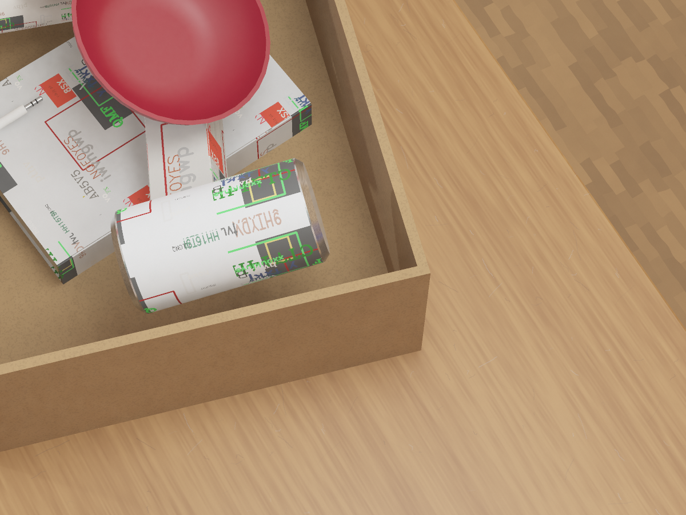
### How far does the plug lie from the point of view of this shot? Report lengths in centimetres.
127.6 centimeters

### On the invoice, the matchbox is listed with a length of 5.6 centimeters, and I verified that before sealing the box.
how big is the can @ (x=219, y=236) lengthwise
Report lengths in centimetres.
12.3 centimeters

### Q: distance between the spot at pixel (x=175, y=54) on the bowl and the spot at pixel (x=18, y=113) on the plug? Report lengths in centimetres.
12.3 centimeters

